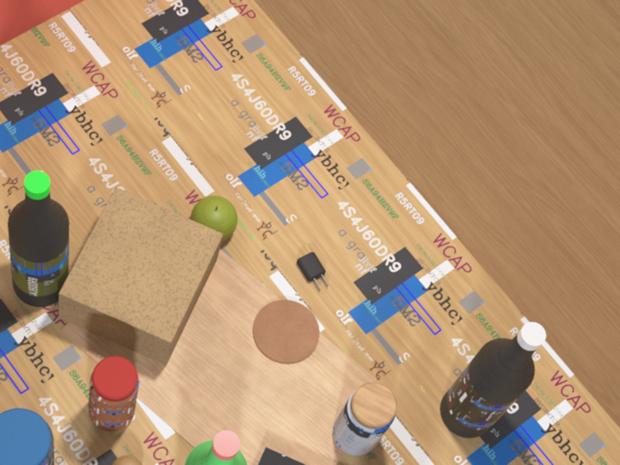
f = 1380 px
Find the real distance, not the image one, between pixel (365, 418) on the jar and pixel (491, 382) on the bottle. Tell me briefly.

That's roughly 0.16 metres.

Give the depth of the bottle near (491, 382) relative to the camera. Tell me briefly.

About 1.72 metres.

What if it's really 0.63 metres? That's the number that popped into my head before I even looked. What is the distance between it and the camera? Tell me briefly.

I'd estimate 1.72 metres.

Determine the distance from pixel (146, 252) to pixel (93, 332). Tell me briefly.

Just about 0.14 metres.

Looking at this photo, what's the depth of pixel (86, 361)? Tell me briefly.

Roughly 1.85 metres.

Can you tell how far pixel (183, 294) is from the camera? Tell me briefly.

Maybe 1.82 metres.

